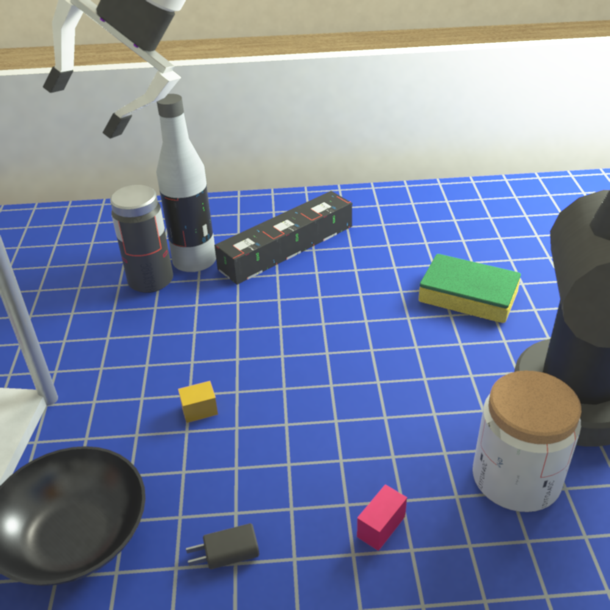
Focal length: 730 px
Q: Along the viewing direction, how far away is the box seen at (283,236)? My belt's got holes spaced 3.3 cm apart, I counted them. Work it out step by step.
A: Actual size ~ 5.9 cm
Edges: (275, 216), (294, 255)
Size in pixels = sqrt((294 - 275)**2 + (255 - 216)**2) = 43 px
Depth = focal length * actual size / size in pixels = 730 * 5.9 / 43 = 100.2 cm
